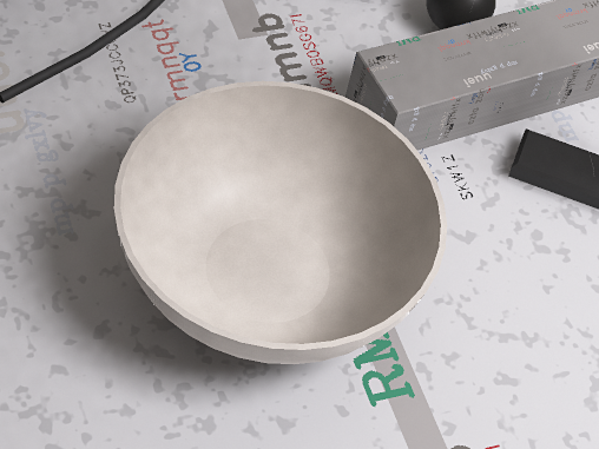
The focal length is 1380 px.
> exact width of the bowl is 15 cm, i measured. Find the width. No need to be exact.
15 cm.
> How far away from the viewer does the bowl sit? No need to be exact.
About 69 cm.
